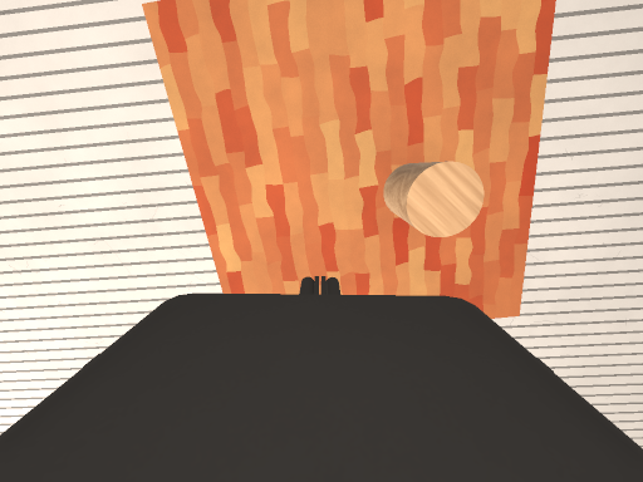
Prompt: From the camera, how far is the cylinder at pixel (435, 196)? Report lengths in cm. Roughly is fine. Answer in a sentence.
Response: The scene depth at the cylinder at pixel (435, 196) is 15 cm.

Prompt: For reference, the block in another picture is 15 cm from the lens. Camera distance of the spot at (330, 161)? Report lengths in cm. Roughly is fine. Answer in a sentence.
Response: Along the camera's viewing axis, the spot at (330, 161) is 21 cm out.

